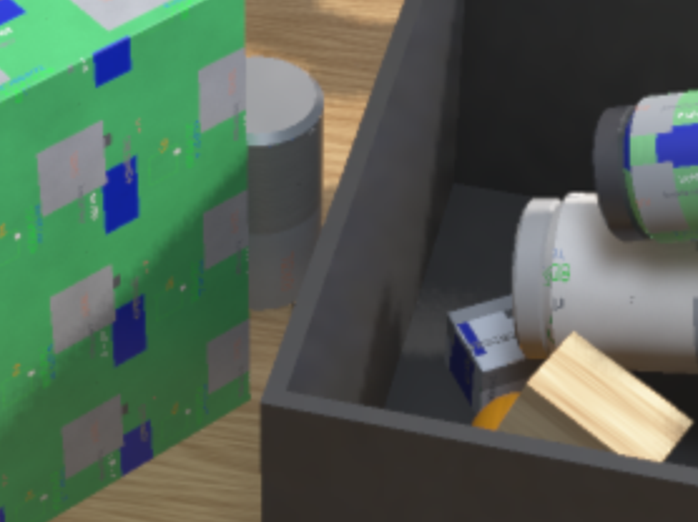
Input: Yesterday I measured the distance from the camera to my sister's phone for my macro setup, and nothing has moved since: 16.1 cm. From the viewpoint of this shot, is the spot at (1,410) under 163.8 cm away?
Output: Yes.
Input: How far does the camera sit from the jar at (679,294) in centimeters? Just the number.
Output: 116.4
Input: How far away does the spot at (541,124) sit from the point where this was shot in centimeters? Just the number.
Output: 133.8
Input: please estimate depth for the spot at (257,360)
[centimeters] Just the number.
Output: 129
